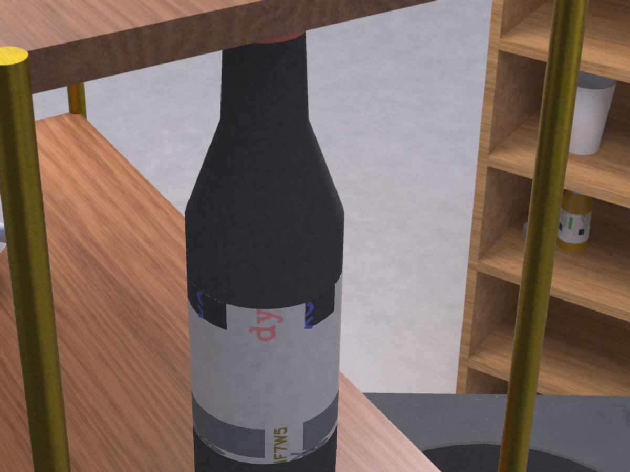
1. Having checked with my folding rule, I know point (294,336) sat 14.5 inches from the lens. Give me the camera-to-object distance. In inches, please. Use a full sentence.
The z-distance from the camera to point (294,336) is 14.5 inches.
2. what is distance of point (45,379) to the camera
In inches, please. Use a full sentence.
In camera coordinates, point (45,379) has a depth of 11.1 inches.
